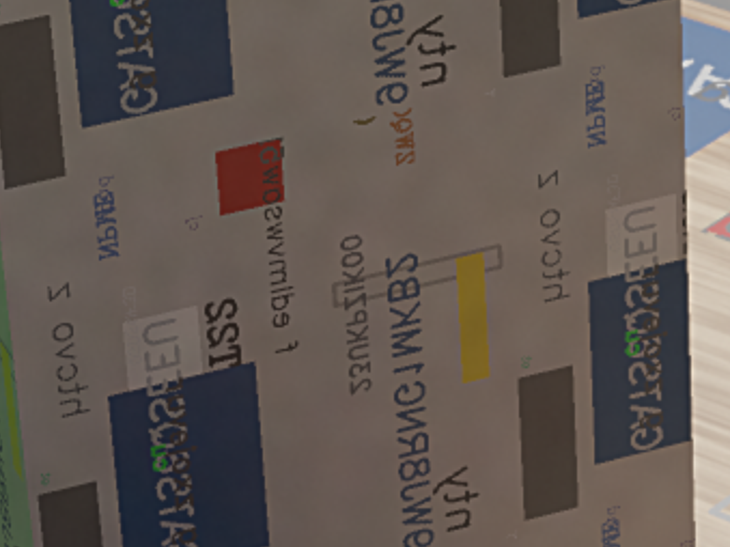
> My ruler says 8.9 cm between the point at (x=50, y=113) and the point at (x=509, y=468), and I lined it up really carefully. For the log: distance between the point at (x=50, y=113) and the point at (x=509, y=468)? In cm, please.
8.9 cm.
